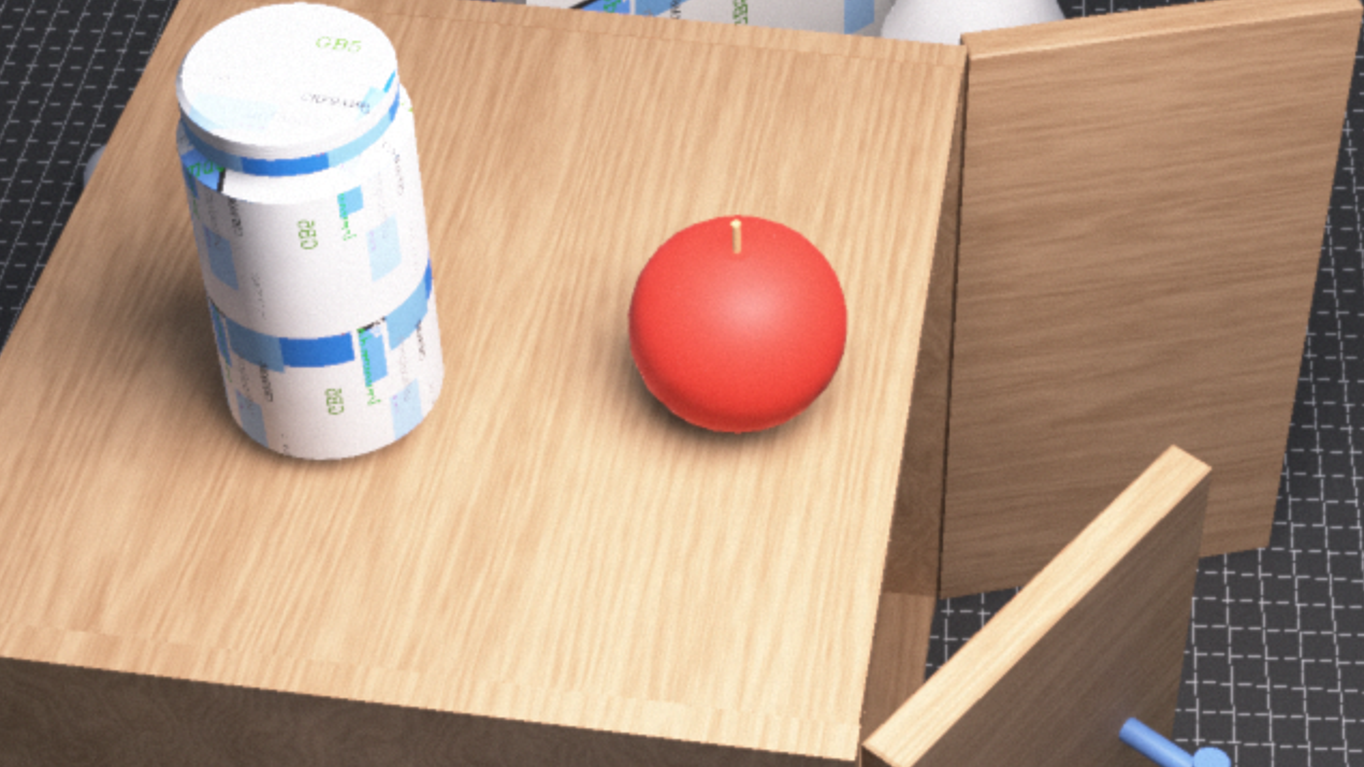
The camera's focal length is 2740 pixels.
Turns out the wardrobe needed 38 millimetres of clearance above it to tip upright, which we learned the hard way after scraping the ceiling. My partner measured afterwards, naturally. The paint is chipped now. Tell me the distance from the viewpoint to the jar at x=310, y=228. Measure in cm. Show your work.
Real size ≈ 6.1 cm
Edges: (198, 253), (421, 209)
Apparent size = sqrt((421 - 198)^2 + (253 - 209)^2) = 227 px
Distance from the camera = focal length * real size / apparent size = 2740 * 6.1 / 227 = 73.6 cm
